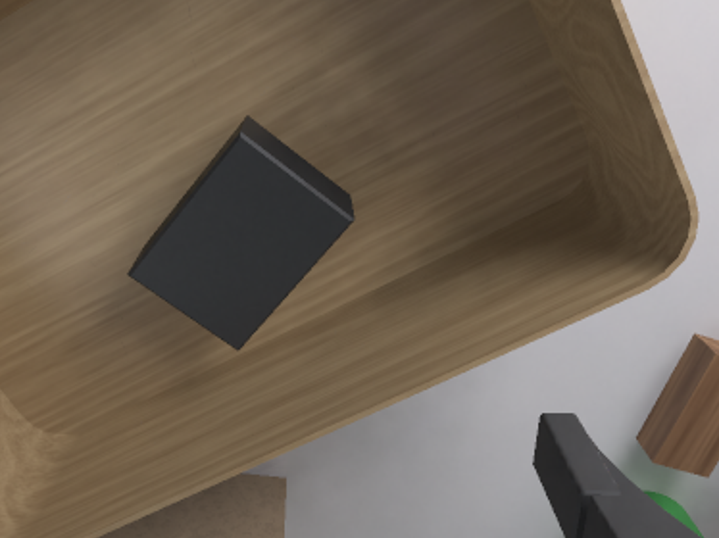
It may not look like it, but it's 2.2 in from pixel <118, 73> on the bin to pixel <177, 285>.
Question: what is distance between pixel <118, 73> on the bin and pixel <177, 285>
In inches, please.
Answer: 2.2 in

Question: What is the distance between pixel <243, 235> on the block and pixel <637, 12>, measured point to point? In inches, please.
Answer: 4.5 in

